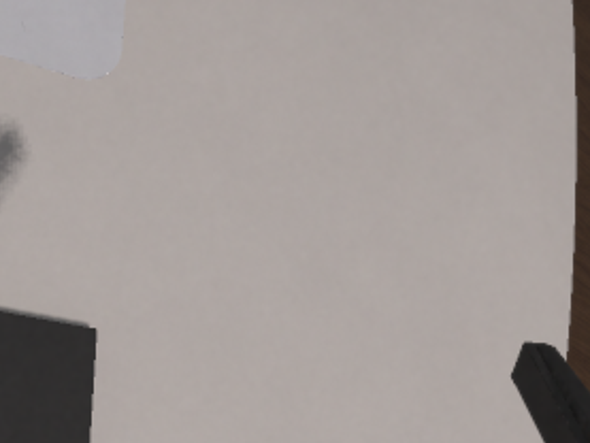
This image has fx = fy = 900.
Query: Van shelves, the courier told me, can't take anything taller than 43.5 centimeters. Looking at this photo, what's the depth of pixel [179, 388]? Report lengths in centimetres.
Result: 21.1
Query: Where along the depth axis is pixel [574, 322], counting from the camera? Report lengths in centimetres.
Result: 182.3
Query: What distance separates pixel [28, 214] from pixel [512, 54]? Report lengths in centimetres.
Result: 21.9
